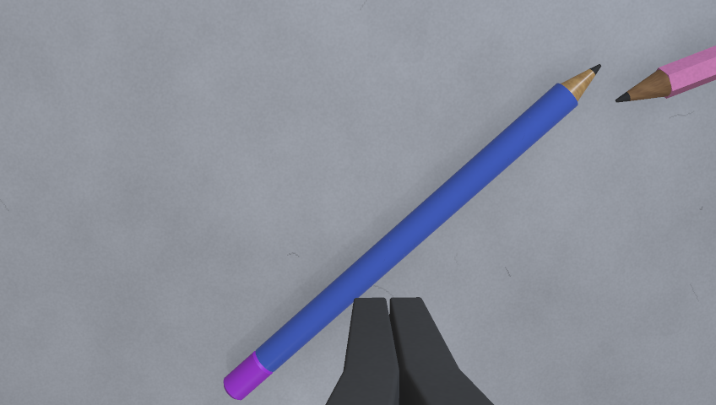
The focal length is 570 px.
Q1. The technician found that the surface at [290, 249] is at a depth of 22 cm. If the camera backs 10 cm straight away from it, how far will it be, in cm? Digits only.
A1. 32

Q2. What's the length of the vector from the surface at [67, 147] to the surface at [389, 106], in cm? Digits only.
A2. 11.9

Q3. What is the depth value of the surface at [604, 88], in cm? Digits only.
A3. 21.3

